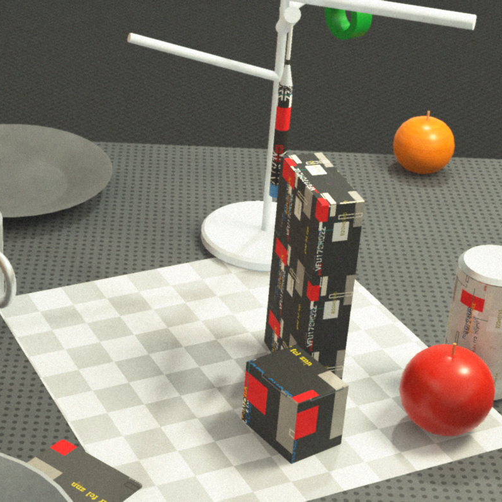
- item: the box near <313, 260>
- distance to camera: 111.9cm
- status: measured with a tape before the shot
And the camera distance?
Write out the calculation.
Depth = 111.9 cm, as given
So the depth is 111.9 cm.
